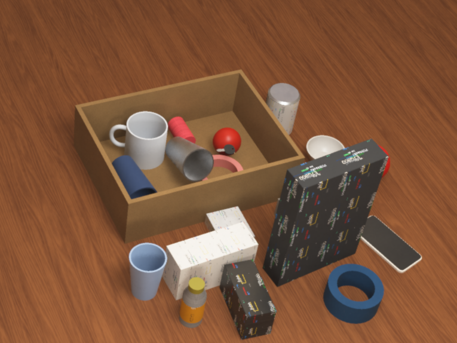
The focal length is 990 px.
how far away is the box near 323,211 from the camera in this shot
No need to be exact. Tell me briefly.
Roughly 6 feet from the viewpoint.

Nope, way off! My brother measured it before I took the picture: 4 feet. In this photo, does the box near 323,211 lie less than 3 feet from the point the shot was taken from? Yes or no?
No

